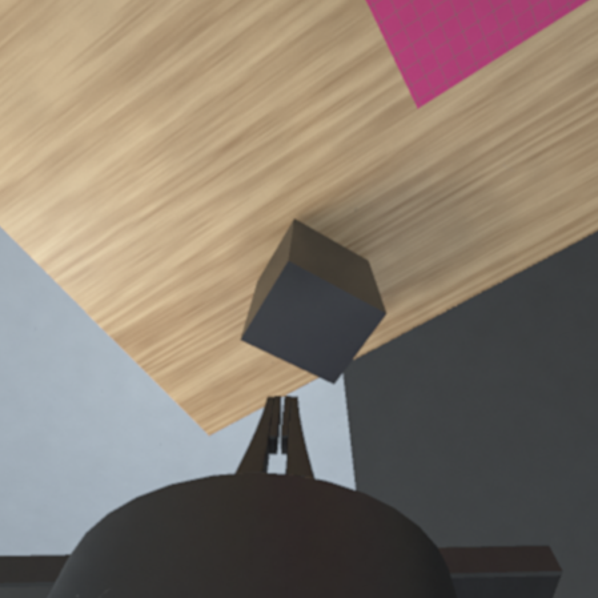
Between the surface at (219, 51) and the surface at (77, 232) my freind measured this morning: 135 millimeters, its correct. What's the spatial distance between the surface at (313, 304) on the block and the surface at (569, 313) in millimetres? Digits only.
529
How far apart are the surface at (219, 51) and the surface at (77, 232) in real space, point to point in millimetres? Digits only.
135
